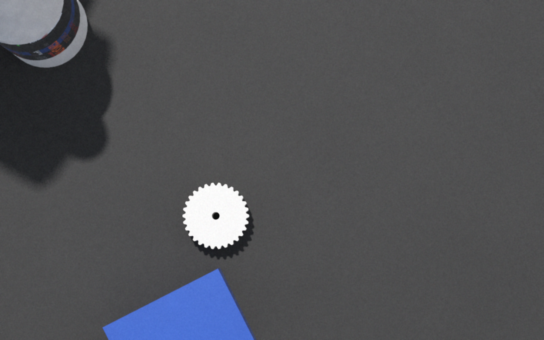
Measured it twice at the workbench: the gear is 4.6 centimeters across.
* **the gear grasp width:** 4.6 centimeters
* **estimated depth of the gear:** 96.7 centimeters
